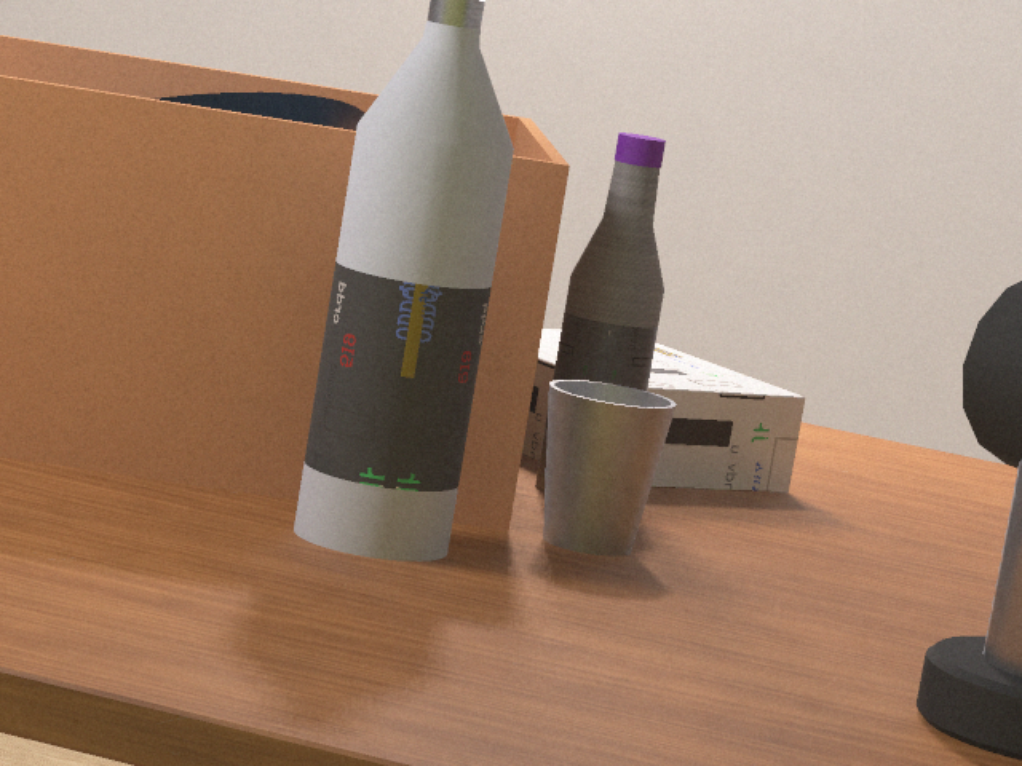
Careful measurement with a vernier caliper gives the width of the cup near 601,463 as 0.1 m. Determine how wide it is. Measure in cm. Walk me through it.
Actual size = 10.0 cm, as given
Answer: 10.0 cm
